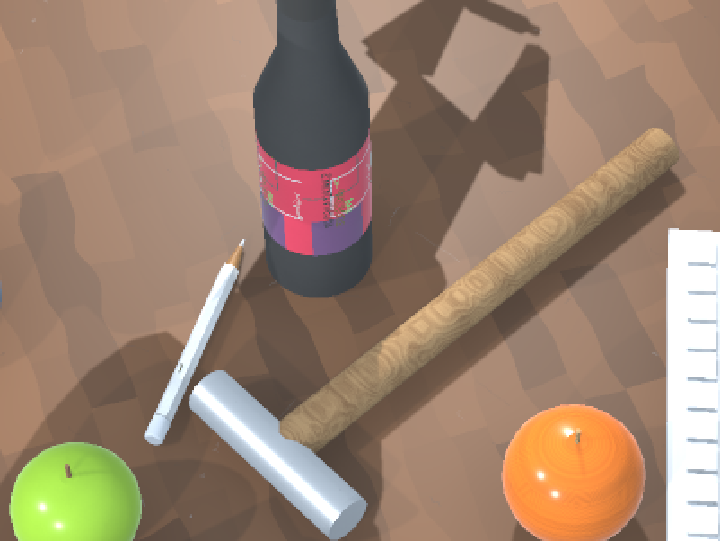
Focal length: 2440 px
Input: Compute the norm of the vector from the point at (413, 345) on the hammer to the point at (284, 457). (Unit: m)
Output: 0.1 m
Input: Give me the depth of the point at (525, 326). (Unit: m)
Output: 1.34 m
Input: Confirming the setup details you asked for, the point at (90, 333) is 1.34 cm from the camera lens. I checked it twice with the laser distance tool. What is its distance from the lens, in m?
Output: Roughly 1.34 m. The 1.34 cm figure must have the wrong number or unit.
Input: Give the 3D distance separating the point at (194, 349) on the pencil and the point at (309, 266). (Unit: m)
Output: 0.08 m
